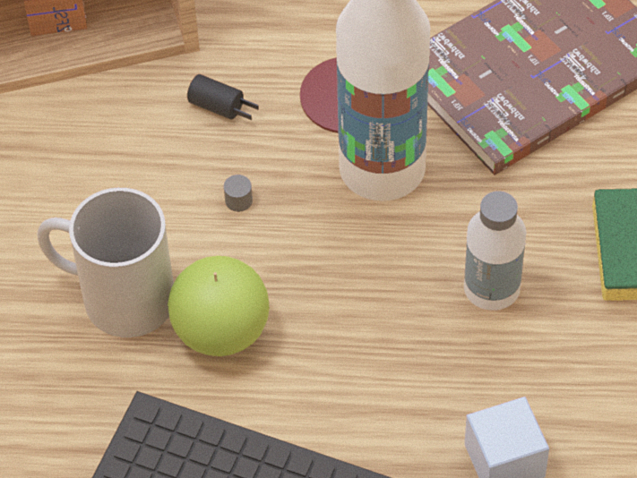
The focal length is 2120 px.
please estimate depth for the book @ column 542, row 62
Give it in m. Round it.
1.9
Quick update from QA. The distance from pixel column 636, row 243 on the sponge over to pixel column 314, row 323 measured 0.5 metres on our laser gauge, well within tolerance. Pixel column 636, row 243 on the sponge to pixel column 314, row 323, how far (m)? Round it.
0.5
